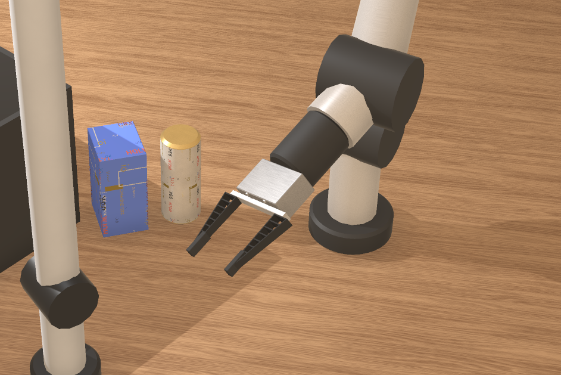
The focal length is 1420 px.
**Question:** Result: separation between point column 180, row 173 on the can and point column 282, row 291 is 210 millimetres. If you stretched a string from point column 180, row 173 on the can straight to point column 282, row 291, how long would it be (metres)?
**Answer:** 0.21 metres

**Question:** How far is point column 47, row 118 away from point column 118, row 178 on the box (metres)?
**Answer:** 0.44 metres

